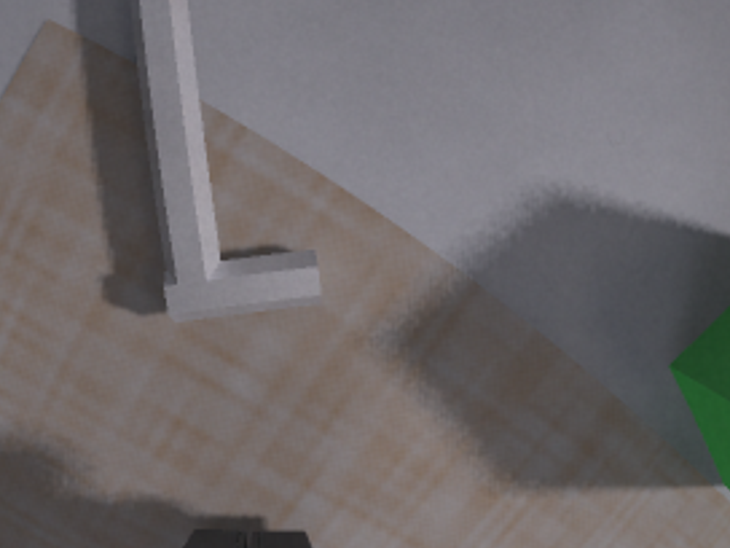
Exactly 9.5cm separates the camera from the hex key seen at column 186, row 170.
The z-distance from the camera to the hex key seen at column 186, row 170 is 9.5cm.
